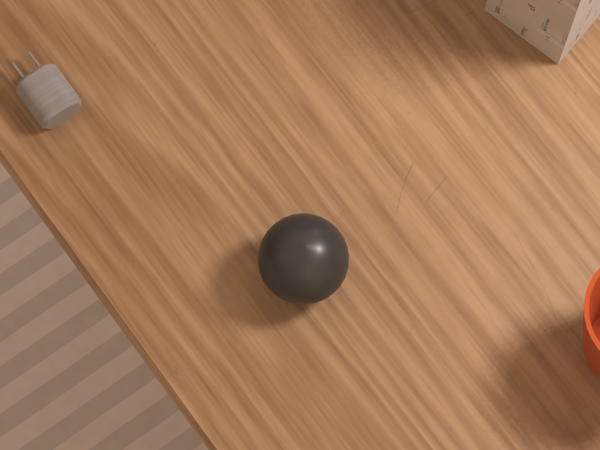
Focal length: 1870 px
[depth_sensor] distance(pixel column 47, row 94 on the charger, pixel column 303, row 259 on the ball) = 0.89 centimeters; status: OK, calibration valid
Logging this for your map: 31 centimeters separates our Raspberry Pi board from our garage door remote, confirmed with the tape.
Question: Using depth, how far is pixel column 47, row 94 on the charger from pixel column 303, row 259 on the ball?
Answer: Roughly 20.5 centimeters. The 0.89 centimeters figure must have the wrong number or unit.

